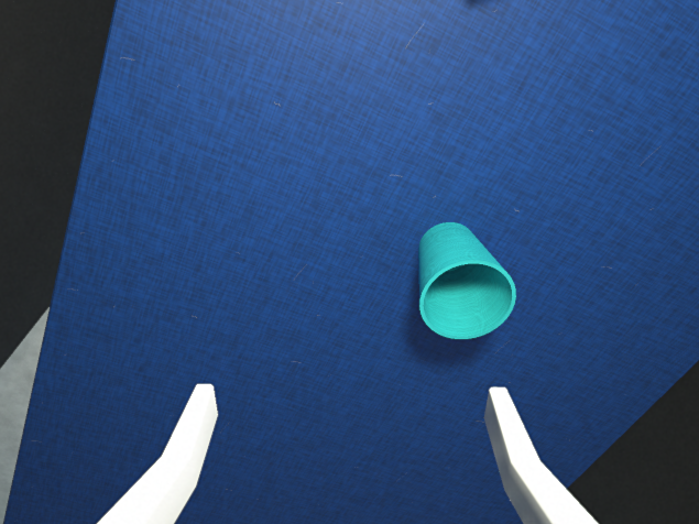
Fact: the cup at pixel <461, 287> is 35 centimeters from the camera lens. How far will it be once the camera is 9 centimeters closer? 26 centimeters
